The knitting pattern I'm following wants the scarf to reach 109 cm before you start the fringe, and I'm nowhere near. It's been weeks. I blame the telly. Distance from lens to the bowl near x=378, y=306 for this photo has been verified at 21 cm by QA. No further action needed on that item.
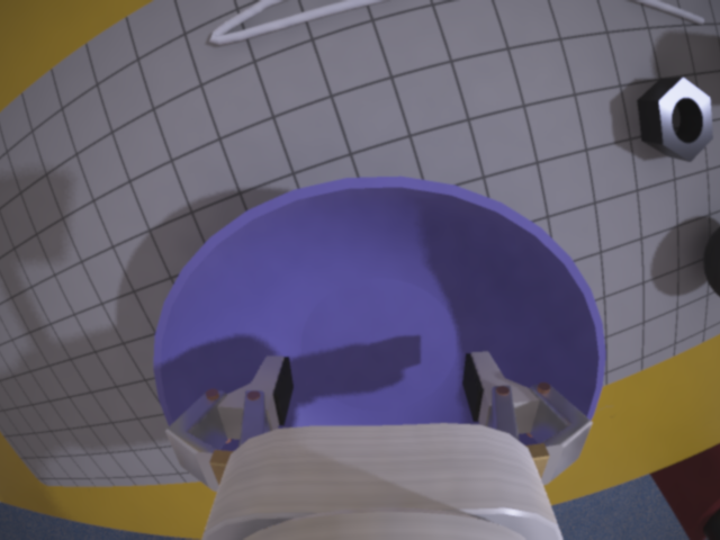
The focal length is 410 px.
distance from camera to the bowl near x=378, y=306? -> 21 cm
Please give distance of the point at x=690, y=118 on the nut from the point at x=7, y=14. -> ~41 cm
